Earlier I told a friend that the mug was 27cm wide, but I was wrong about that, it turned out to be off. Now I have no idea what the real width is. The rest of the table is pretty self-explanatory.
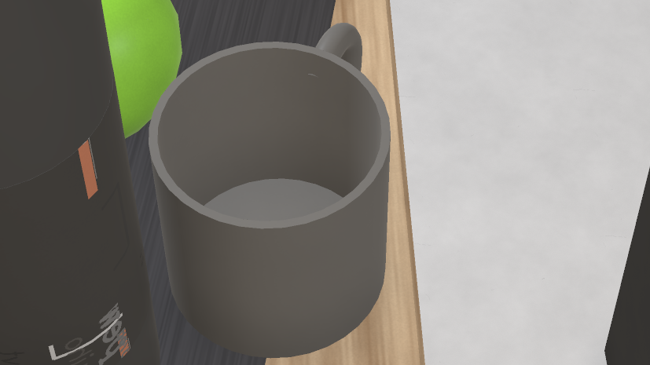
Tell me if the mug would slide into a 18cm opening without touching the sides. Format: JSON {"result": true}
